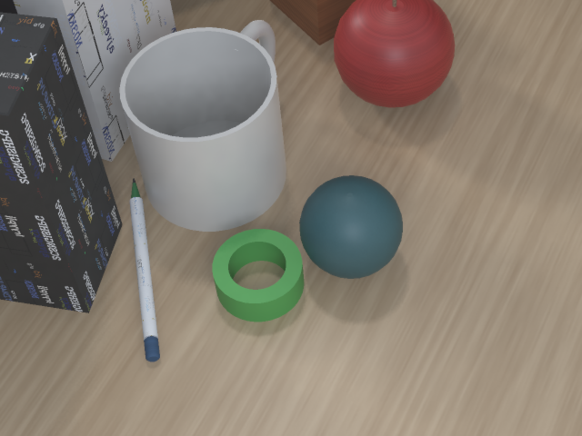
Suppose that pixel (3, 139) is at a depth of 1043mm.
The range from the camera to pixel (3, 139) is 1043mm.
